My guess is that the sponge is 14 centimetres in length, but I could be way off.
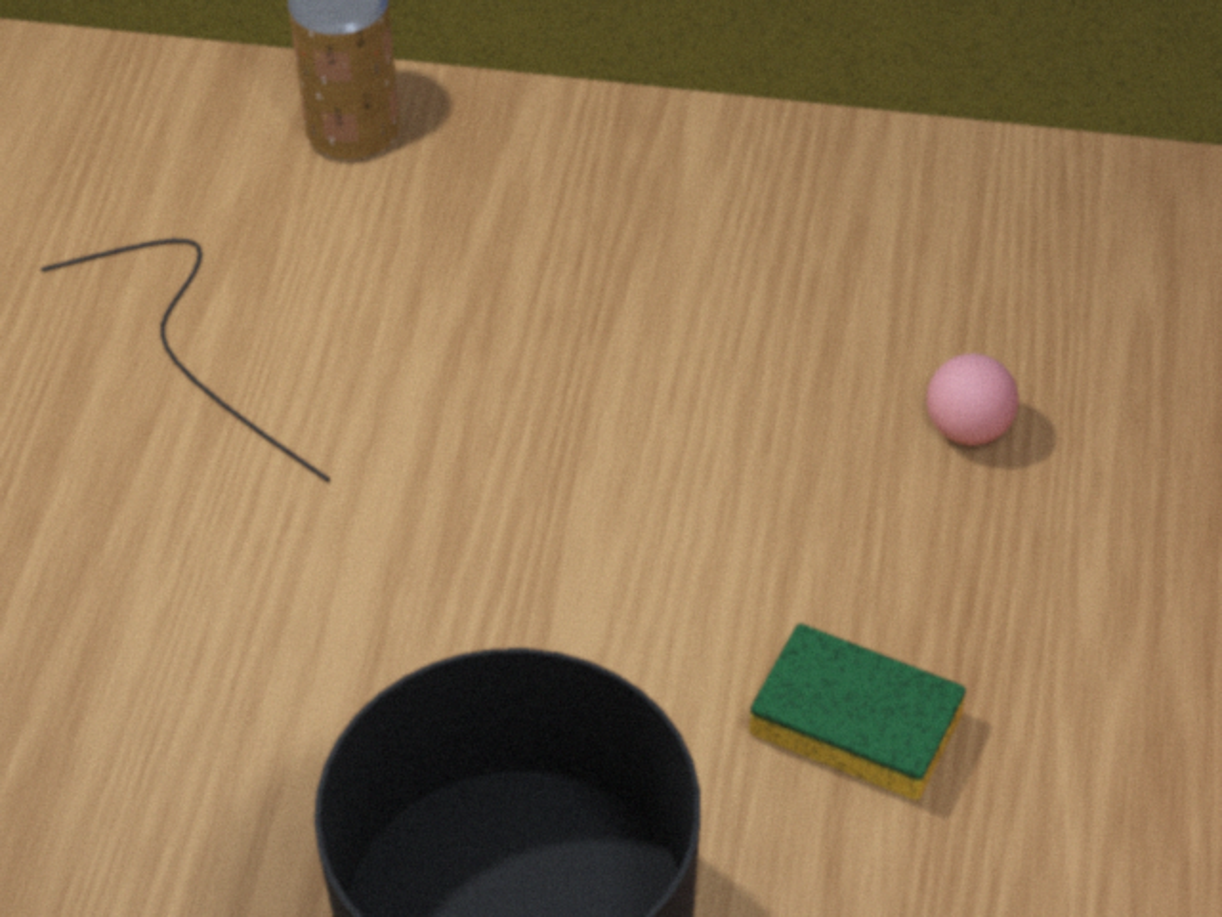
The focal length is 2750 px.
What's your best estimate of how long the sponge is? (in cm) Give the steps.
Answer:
Depth ≈ 156.0 cm
Edges: (769, 674), (945, 745)
Apparent size = √((945 − 769)² + (745 − 674)²) = 190 px
Physical size = depth × apparent size ÷ focal length = 156.0 × 190 ÷ 2750 = 10.8 cm
